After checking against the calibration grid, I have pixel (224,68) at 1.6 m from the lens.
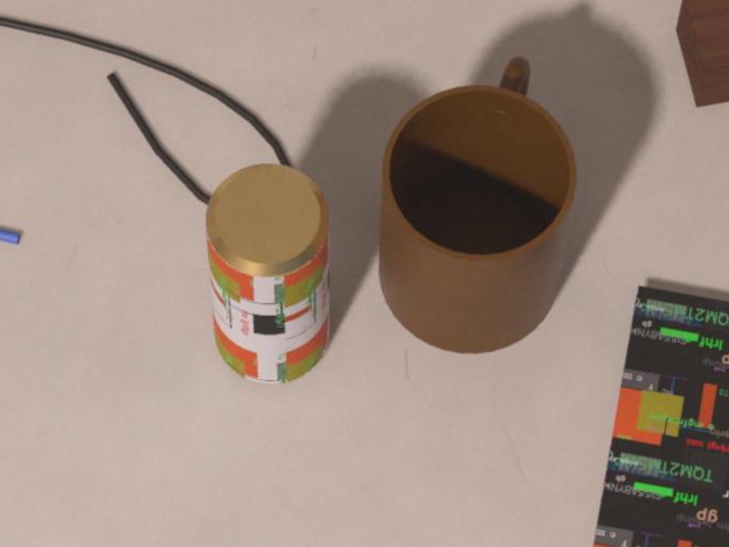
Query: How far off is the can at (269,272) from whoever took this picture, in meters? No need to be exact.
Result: ~1.4 m
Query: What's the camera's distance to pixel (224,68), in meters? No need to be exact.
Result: 1.6 m
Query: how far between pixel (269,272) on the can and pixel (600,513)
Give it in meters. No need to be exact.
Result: ~0.2 m
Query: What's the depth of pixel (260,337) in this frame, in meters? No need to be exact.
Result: ~1.5 m
